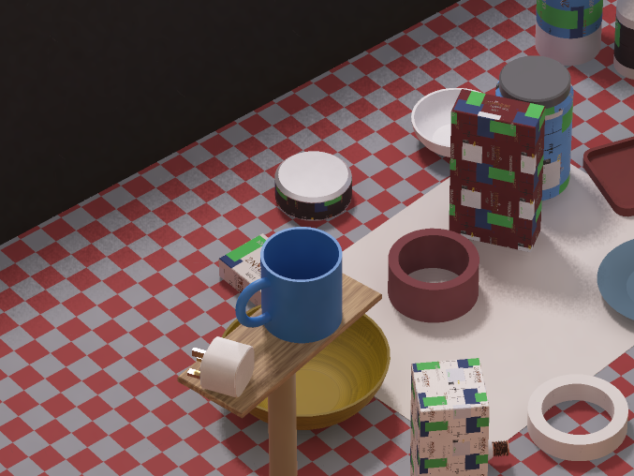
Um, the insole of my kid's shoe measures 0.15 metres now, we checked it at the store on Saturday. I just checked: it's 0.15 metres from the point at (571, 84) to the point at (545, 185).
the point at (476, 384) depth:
5.31 metres
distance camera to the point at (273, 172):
6 metres
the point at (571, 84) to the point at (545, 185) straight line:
0.15 metres
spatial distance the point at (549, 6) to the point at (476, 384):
0.97 metres
